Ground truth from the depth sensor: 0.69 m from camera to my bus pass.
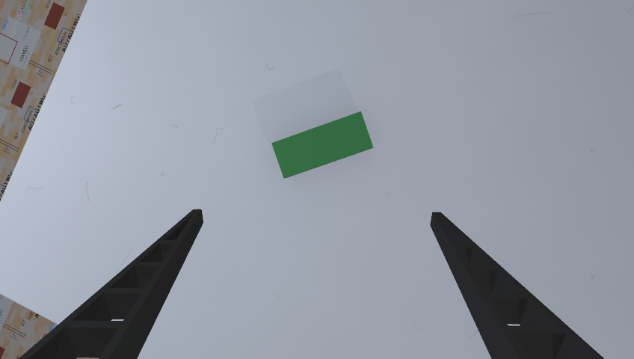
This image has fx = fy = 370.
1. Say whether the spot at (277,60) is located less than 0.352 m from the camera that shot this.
Yes.
